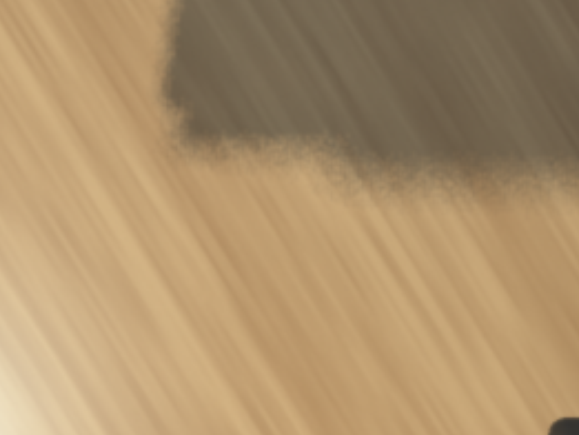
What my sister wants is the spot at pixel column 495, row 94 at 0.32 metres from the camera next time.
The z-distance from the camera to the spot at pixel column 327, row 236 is 0.258 metres.
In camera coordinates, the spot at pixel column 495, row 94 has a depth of 0.261 metres.
